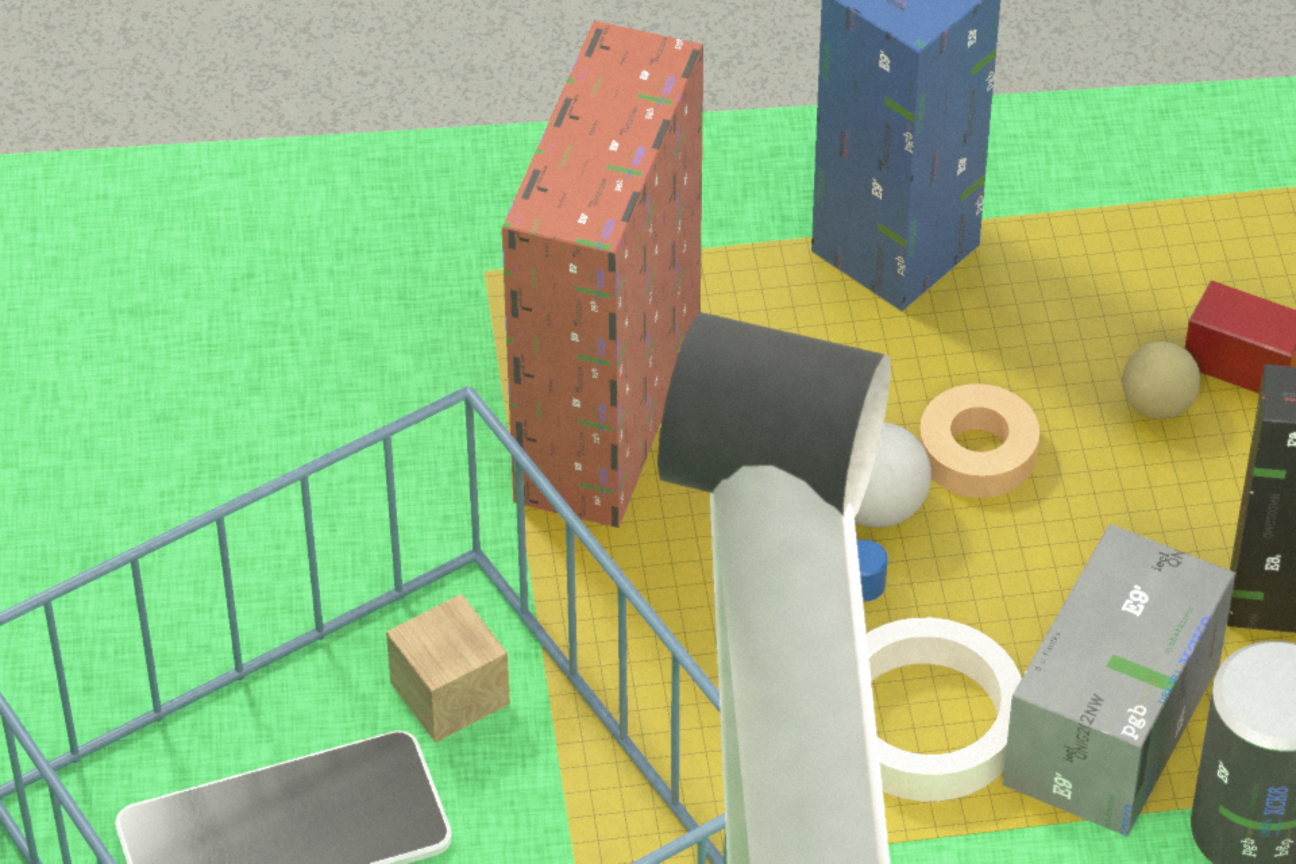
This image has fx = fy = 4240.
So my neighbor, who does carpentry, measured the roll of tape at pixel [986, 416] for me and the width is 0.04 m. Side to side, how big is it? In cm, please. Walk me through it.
True span = 4.0 cm (as stated)
No estimate is needed, so the answer is 4.0 cm.
